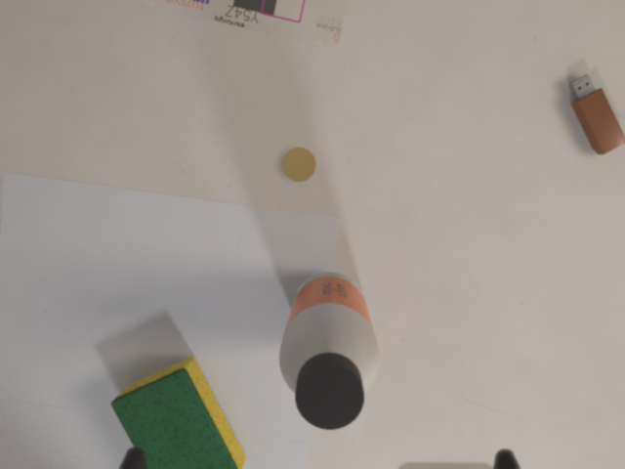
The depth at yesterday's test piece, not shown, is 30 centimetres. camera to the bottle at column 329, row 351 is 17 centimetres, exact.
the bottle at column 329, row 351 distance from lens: 17 centimetres
